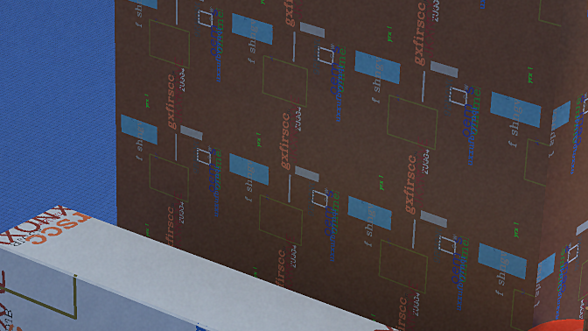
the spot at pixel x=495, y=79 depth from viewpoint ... 62.1 centimetres.
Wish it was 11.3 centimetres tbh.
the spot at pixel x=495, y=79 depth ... 62.1 centimetres.
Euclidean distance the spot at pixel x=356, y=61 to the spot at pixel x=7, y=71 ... 285.6 centimetres.
